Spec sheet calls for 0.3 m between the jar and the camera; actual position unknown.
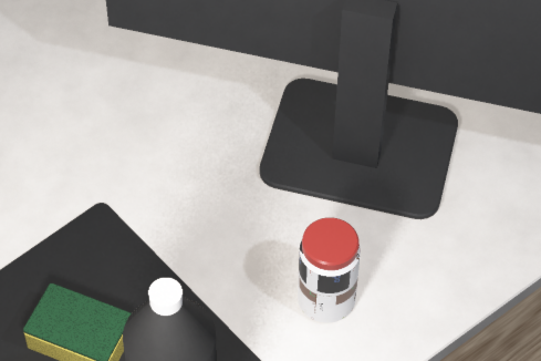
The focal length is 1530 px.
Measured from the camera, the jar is 1.6 m away.
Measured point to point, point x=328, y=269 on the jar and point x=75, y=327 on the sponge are 0.3 m apart.
